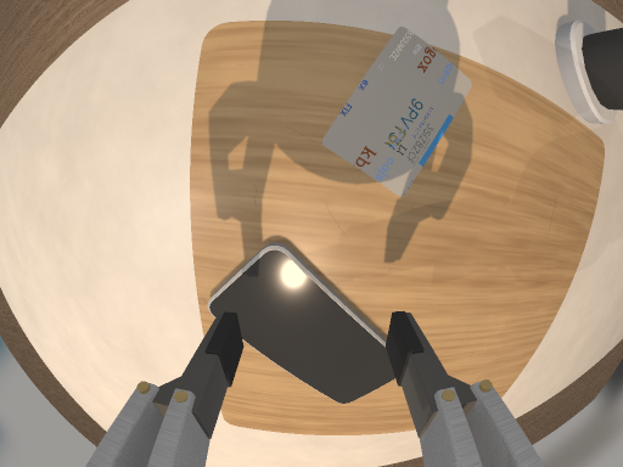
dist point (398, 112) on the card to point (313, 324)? 13.4 cm.
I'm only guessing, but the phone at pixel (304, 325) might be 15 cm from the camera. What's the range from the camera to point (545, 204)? 13.4 cm.
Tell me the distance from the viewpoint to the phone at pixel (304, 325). 15.5 cm.
